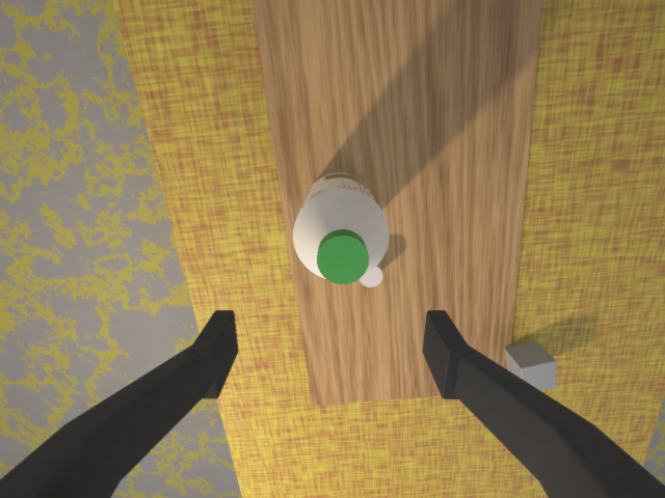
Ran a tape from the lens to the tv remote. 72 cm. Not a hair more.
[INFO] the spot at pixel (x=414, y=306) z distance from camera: 37 cm
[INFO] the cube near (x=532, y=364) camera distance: 35 cm
